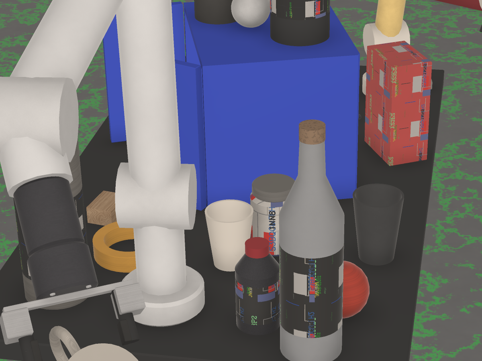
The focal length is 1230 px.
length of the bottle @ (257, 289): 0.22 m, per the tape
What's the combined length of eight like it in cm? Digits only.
176
